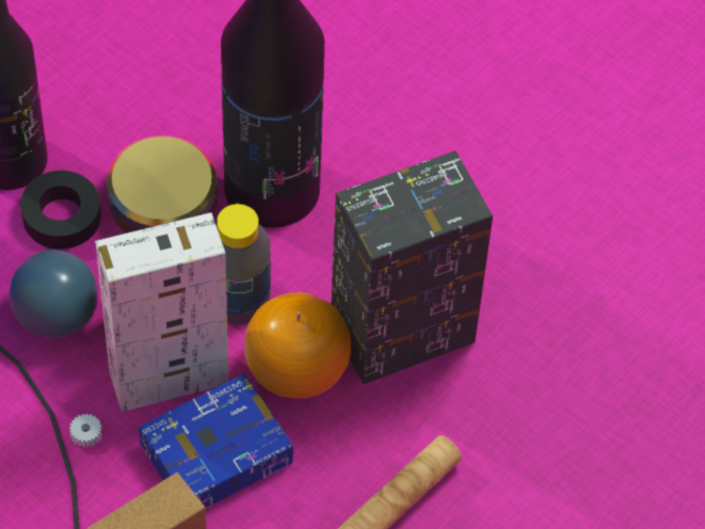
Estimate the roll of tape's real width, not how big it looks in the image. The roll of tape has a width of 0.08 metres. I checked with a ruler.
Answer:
0.08 metres
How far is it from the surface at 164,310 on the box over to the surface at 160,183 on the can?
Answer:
0.26 metres
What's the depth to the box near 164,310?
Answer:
2.35 metres
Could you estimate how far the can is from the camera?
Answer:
2.56 metres
